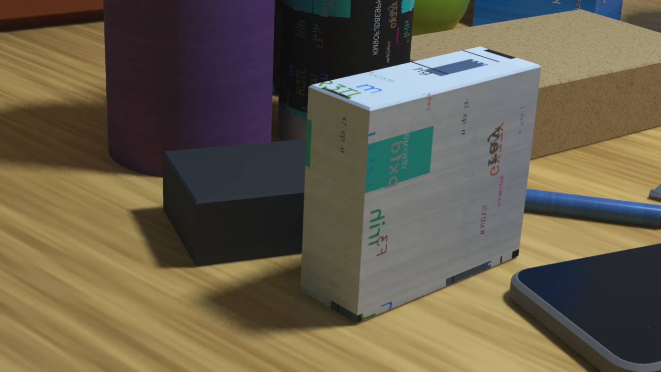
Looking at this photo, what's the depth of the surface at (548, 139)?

About 0.504 m.

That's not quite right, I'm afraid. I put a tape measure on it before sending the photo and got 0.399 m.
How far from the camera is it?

0.399 m.

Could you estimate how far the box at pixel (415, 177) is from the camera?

About 0.282 m.

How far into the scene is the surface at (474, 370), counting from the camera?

About 0.268 m.

